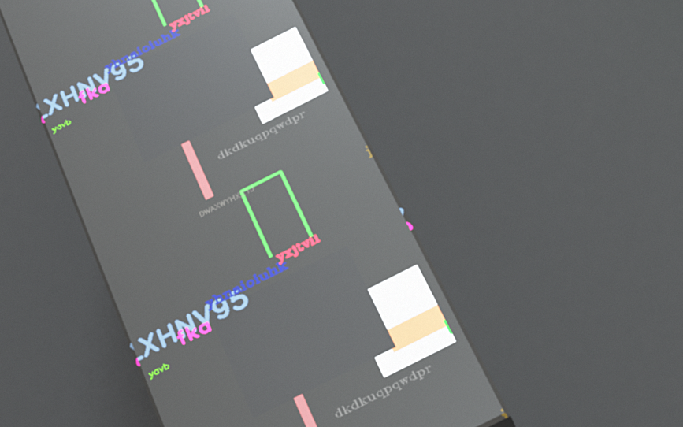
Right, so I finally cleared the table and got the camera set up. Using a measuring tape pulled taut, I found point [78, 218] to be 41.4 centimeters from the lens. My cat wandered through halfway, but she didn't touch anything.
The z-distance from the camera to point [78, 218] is 41.4 centimeters.
